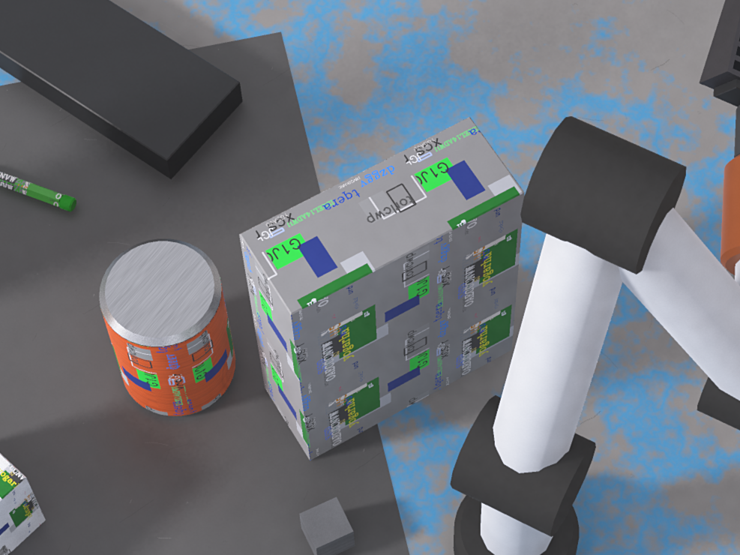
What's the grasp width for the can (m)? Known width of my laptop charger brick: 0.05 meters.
0.07 meters
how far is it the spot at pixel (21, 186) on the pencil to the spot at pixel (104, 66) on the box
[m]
0.1 meters
